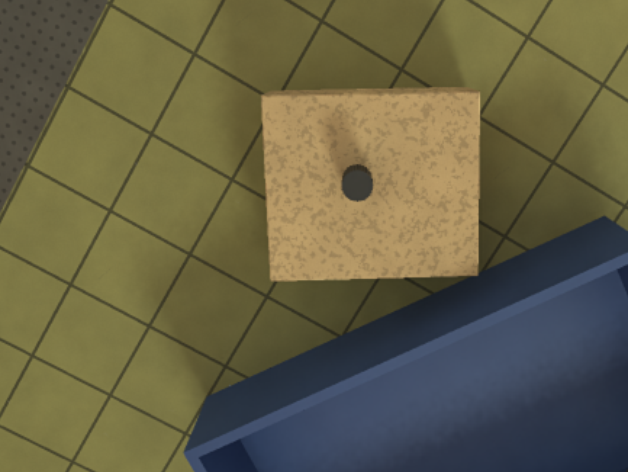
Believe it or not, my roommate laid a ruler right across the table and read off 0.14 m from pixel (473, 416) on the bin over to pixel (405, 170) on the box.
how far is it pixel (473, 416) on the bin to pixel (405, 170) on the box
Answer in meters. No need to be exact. 0.14 m
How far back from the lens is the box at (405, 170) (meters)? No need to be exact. Roughly 0.29 m
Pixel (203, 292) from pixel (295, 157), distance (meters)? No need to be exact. Roughly 0.09 m
